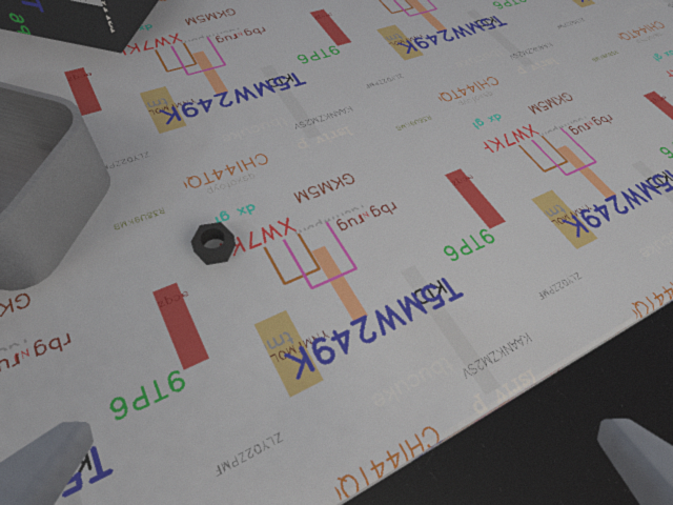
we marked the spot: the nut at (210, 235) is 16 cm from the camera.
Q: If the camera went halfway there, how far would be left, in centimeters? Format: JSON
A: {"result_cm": 8}
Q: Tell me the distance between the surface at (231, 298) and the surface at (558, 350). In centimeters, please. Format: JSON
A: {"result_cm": 10}
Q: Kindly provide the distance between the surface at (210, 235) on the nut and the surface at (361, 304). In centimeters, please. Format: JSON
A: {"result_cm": 5}
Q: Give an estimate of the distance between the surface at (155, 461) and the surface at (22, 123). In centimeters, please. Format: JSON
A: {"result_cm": 12}
